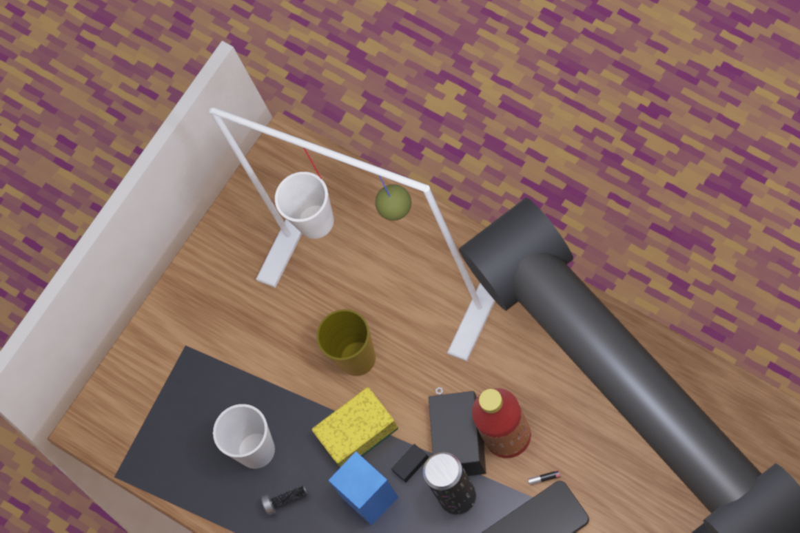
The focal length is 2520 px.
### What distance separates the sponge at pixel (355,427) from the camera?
3.54 m or so.

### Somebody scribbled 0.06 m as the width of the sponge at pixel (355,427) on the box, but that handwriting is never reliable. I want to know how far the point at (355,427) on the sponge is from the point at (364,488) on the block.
0.12 m

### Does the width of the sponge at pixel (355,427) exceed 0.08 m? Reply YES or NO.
YES

